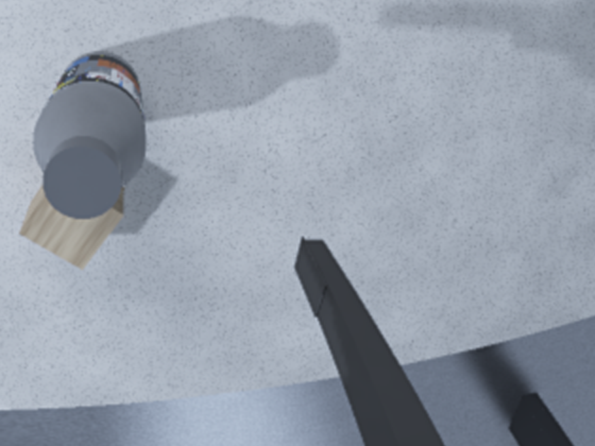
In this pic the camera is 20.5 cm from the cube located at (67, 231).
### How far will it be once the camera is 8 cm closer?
It works out to 12.5 cm.

